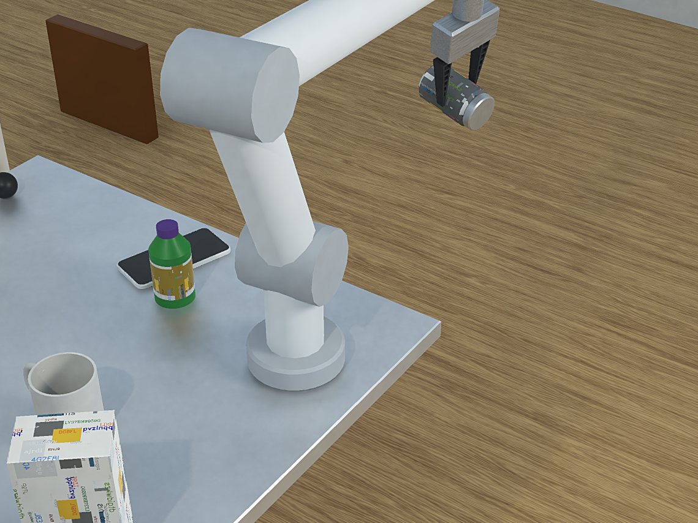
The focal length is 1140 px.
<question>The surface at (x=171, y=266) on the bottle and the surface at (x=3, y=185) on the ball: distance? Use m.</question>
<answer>Approximately 0.42 metres.</answer>
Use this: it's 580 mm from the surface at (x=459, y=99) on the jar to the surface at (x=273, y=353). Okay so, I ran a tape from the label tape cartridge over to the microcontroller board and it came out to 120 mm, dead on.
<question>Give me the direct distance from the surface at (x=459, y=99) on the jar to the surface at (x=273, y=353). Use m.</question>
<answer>0.58 metres.</answer>
